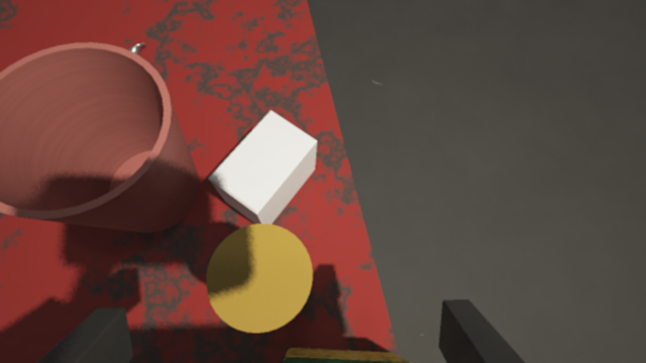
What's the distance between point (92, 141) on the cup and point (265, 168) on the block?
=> 10 centimetres
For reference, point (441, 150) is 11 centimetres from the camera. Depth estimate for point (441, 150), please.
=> 11 centimetres
